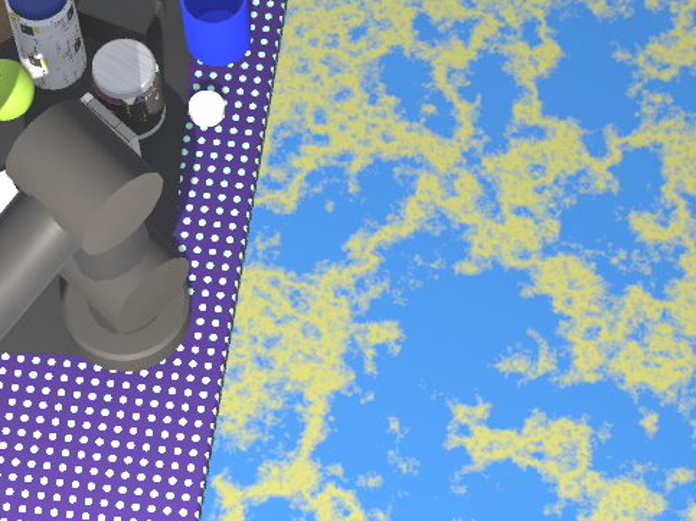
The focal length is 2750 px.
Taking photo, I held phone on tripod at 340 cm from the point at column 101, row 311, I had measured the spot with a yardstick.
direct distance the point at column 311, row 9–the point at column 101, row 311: 154 cm
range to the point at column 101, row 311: 340 cm
